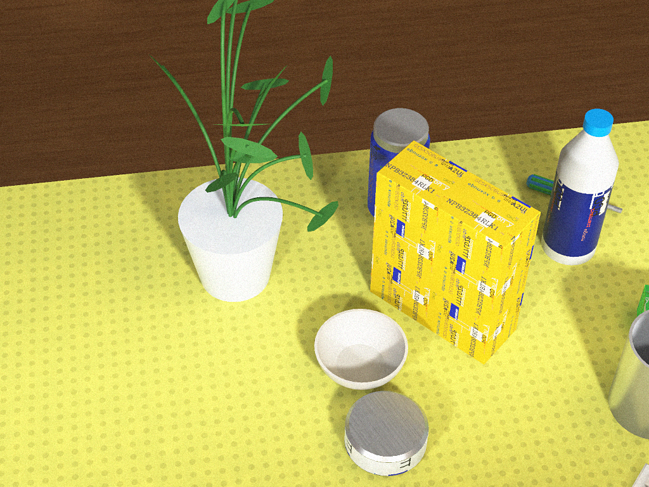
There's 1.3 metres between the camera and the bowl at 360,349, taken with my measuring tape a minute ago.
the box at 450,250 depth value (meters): 1.21
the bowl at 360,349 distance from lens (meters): 1.3
